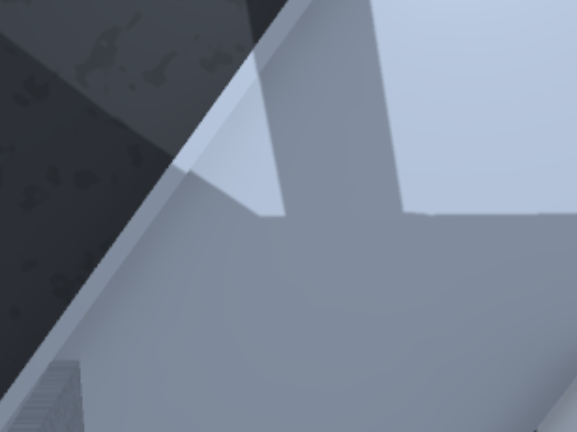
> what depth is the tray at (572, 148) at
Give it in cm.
Approximately 26.5 cm
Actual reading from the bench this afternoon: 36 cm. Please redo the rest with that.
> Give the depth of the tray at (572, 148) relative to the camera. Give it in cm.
36 cm
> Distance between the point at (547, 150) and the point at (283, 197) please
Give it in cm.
Approximately 8.3 cm
